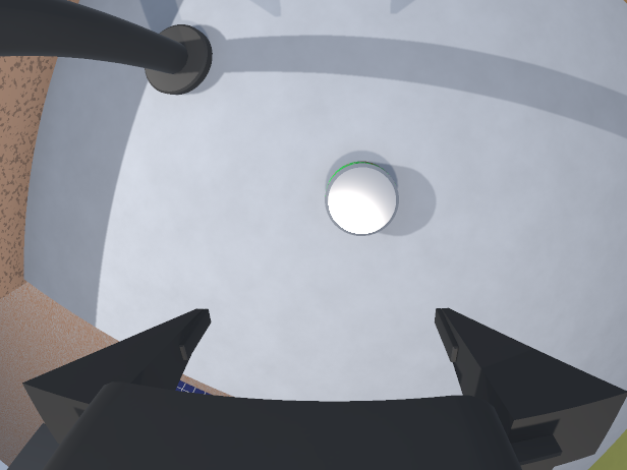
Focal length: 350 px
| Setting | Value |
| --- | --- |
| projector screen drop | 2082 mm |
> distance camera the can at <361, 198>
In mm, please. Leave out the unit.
394
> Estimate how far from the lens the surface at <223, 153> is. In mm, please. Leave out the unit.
427
